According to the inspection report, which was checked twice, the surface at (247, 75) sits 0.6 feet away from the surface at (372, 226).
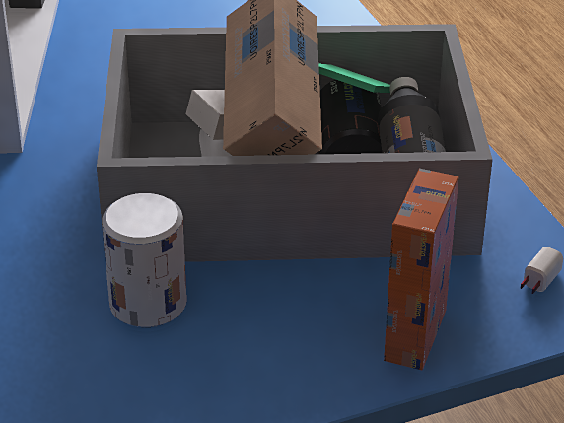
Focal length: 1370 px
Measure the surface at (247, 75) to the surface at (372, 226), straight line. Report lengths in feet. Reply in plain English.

A straight line from the surface at (247, 75) to the surface at (372, 226) would be 0.6 feet long.

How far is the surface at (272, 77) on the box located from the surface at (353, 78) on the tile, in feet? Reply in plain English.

A string stretched from the surface at (272, 77) on the box to the surface at (353, 78) on the tile would measure 0.4 feet.

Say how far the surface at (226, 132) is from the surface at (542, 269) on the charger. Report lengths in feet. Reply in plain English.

Going straight from the surface at (542, 269) on the charger to the surface at (226, 132) covers 1 foot.

